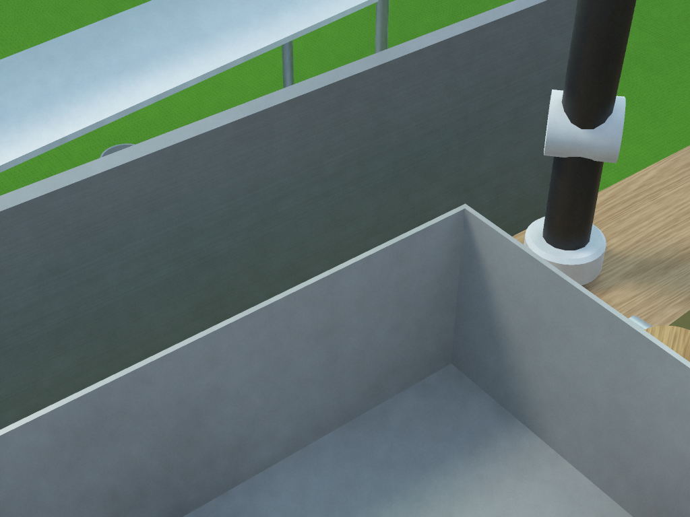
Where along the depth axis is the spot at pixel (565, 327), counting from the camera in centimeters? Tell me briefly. Close to 82.3 cm.
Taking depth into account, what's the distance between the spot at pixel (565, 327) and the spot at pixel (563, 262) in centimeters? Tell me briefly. About 22.1 cm, straight-line.
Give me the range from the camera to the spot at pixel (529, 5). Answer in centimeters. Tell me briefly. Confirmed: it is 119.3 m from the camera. It looks closer to 119.3 cm, so I'd double-check that 119.3 m.
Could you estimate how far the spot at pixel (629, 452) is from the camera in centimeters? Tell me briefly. Around 82 cm.
